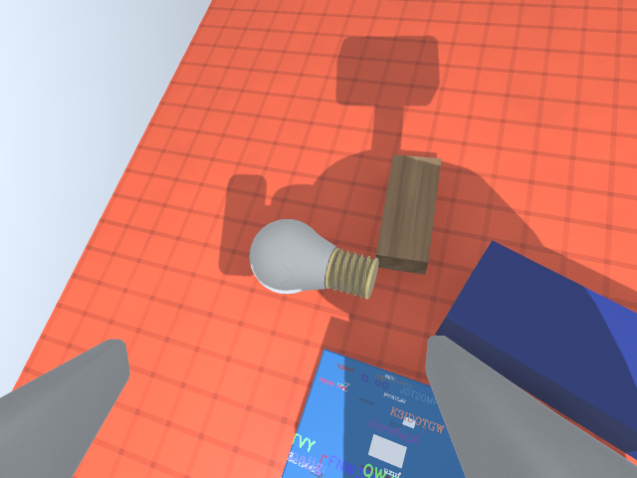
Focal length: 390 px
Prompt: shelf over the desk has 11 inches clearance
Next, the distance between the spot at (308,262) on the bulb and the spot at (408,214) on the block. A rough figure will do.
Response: ~3 inches

